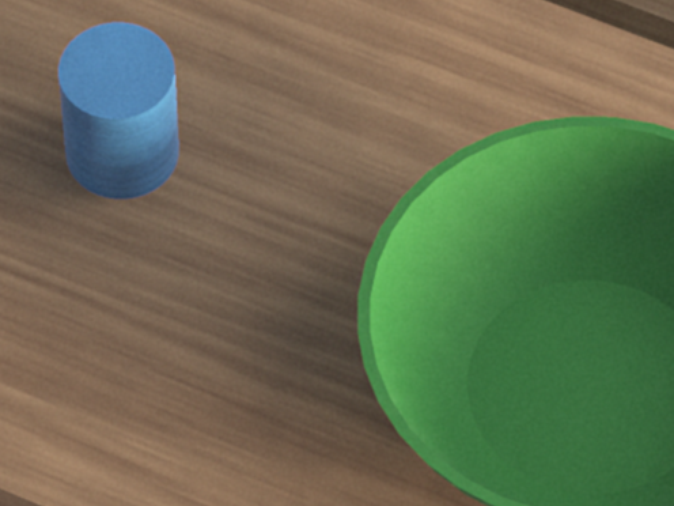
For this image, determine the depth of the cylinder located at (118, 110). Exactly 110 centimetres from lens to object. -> 110 centimetres
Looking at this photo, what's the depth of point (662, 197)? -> 110.5 centimetres
